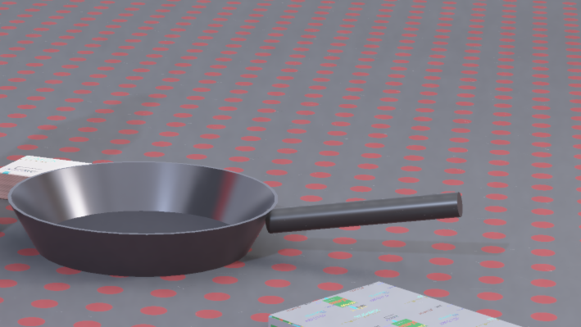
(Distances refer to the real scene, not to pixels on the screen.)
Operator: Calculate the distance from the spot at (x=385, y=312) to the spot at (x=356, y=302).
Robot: 0.03 m.
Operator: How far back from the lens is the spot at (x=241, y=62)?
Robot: 2.59 m.
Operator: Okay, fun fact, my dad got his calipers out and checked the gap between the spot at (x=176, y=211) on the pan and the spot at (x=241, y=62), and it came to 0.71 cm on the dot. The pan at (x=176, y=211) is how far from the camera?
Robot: 1.91 m.
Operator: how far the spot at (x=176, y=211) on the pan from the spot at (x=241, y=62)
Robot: That 0.71 cm doesn't fit this picture. I'd estimate 0.71 m.
